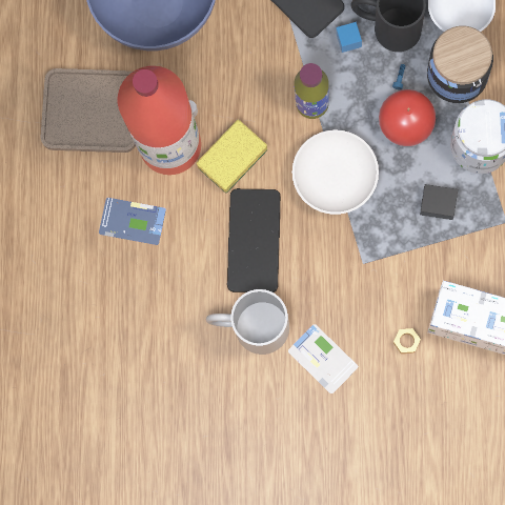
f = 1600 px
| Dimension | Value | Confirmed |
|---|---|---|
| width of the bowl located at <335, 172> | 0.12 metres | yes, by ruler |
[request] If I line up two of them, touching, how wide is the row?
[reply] Going by the figure you gave, it's 0.24 metres.
